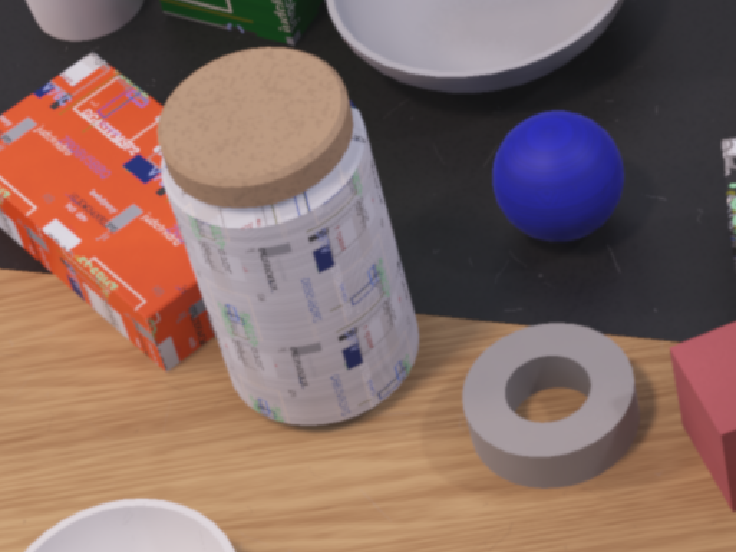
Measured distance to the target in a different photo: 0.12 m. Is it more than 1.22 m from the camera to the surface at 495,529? nope
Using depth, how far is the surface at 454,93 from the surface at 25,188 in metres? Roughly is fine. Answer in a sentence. It's about 0.18 m.
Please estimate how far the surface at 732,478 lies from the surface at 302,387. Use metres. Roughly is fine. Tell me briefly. Roughly 0.16 m.
